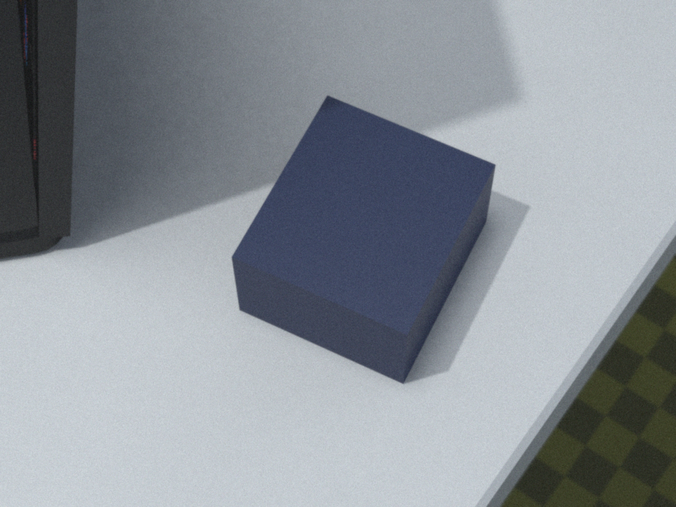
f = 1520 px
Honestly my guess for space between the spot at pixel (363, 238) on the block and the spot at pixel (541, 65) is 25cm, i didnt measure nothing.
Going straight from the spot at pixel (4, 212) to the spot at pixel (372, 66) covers 11cm.
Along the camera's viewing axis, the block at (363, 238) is 36.9cm out.
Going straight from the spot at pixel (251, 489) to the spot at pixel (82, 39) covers 14.4cm.
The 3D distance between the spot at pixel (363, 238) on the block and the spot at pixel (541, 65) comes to 9.2cm.
